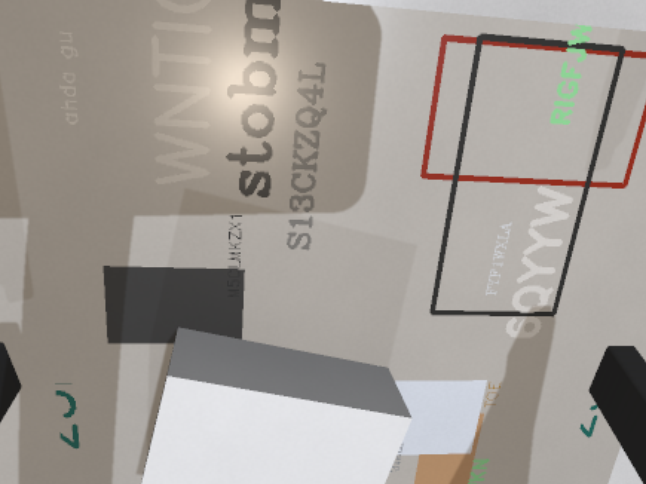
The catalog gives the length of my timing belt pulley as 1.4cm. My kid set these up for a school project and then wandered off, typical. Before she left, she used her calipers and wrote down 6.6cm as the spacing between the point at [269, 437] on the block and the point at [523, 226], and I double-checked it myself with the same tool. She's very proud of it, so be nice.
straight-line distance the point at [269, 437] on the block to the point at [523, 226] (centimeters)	6.6
